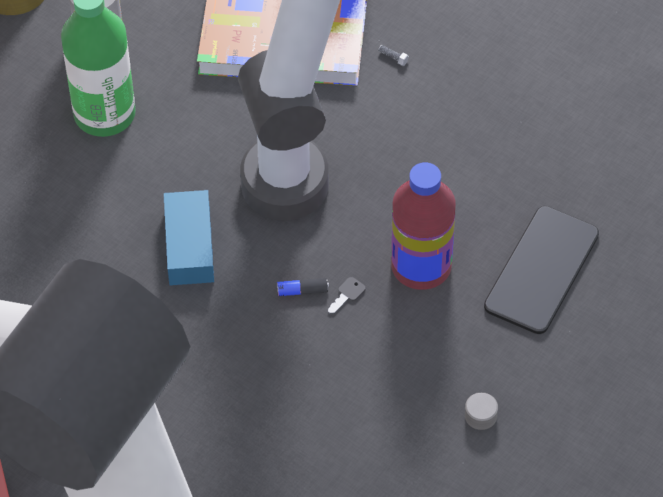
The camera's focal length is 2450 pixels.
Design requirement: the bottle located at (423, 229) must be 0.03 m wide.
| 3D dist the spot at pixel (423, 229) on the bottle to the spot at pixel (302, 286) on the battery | 0.15 m. |
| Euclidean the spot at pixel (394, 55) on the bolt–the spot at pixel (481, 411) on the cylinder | 0.45 m. |
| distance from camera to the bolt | 2.61 m. |
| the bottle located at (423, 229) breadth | 0.06 m. |
